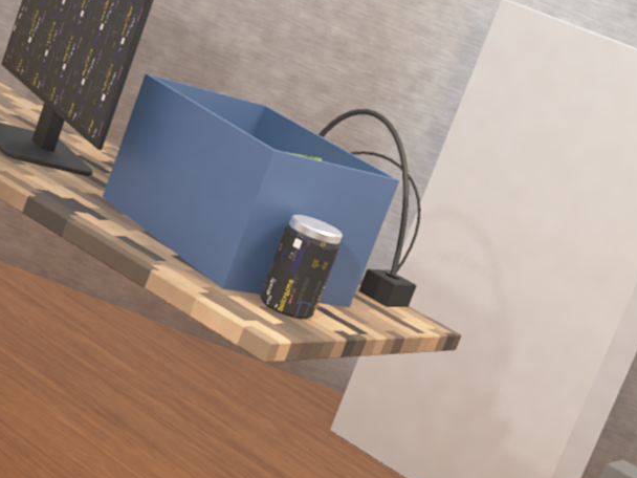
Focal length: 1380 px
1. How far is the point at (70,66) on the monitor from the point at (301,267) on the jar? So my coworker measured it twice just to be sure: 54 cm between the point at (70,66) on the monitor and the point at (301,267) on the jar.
54 cm.
